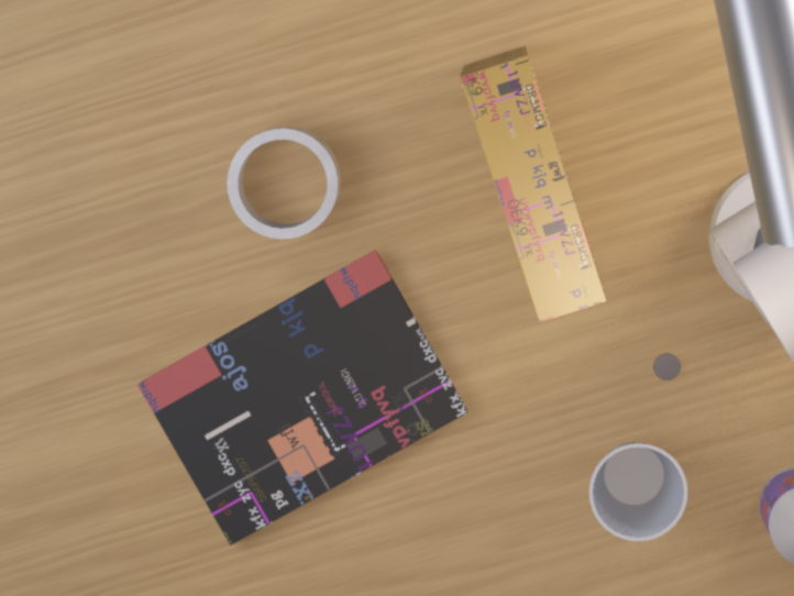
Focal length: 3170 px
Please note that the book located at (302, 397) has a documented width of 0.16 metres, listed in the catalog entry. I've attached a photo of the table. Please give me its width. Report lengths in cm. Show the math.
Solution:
True size = 16.0 cm (as stated)
There's nothing to calculate: the width is 16.0 cm.
